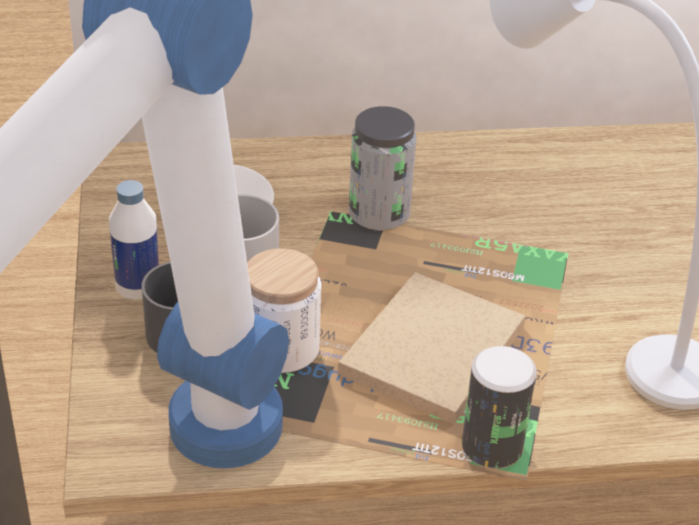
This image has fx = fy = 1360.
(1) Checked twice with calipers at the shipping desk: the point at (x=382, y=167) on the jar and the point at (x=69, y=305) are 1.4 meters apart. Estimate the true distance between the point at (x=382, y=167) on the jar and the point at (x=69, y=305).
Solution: 1.4 meters
